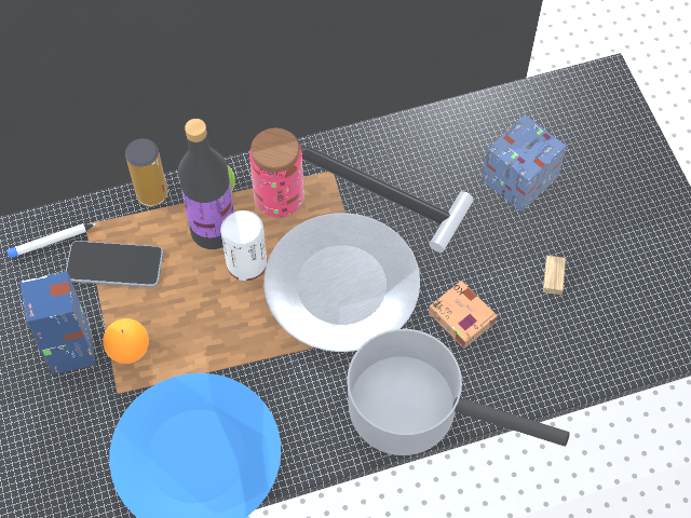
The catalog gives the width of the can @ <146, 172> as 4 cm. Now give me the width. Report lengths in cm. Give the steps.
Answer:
Physical size ≈ 4.0 cm (from the question)
No estimate is needed, so the answer is 4.0 cm.
